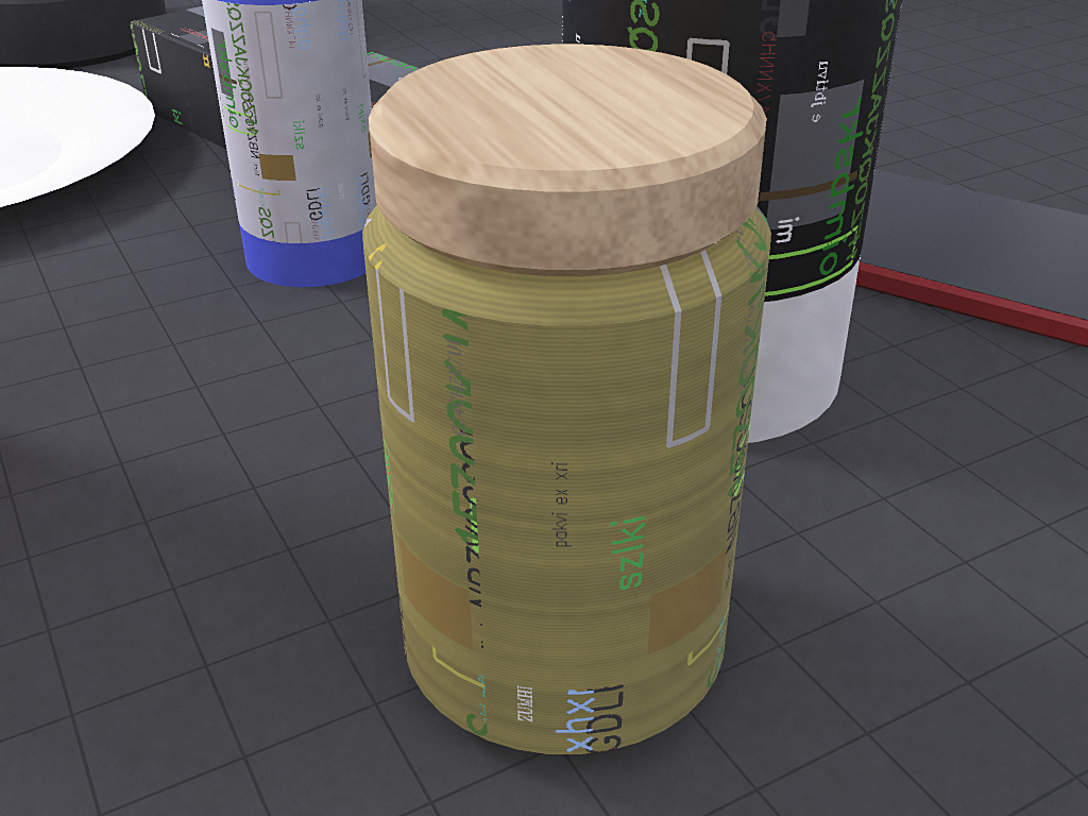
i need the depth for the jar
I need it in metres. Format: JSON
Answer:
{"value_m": 0.159}
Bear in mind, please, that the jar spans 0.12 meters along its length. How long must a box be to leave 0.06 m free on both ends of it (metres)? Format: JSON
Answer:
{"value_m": 0.24}
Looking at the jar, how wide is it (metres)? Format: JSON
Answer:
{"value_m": 0.059}
